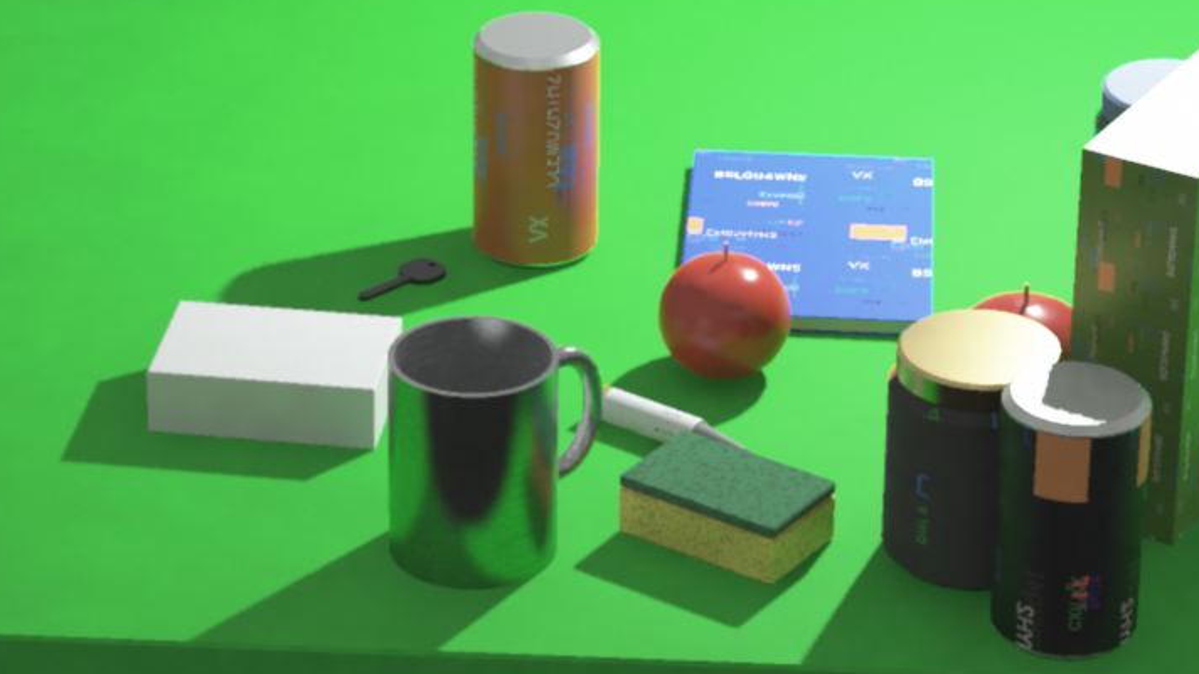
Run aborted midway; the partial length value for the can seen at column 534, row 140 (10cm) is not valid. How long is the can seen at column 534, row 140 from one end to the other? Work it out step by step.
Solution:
Depth: about 251.9 cm
Endpoints: (535, 12), (535, 268)
Span in the image = 268 - 12 = 256 px
Focal length: about 4830 px
Actual span = depth * span in the image / focal length = 251.9 * 256 / 4830 = 13.4 cm
